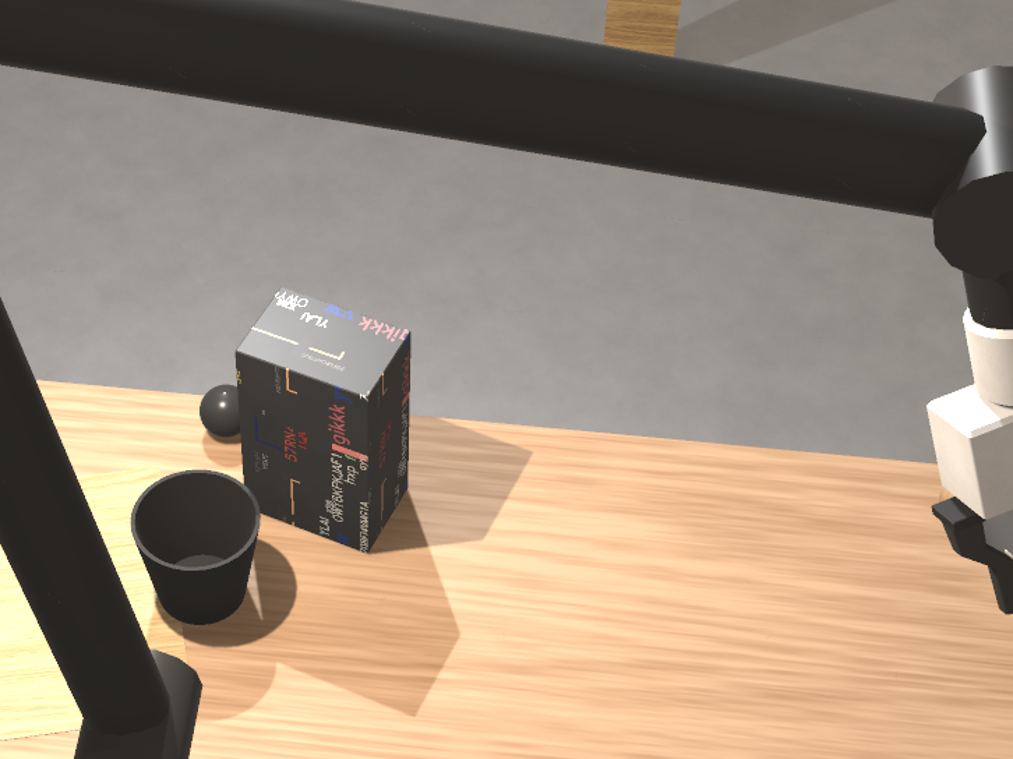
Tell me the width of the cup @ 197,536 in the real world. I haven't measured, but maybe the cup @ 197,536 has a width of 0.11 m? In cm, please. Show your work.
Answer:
Distance: about 152.3 cm
Edge pixels: (147, 567), (260, 520)
Size in the image = sqrt((260 - 147)^2 + (567 - 520)^2) = 122 px
Focal length: about 2240 px
Actual size = distance * size in the image / focal length = 152.3 * 122 / 2240 = 8.3 cm
